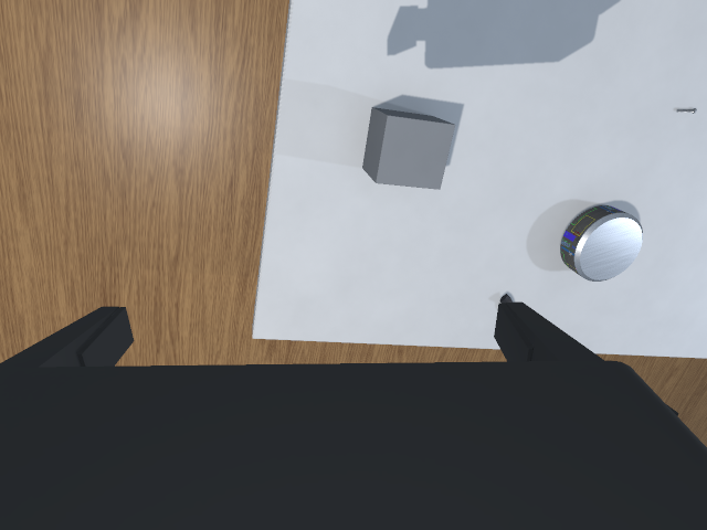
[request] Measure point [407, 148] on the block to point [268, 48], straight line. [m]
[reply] Approximately 0.792m
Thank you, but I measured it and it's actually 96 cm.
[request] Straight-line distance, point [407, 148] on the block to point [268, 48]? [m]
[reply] 0.96m
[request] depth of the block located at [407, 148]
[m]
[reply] Approximately 0.459m
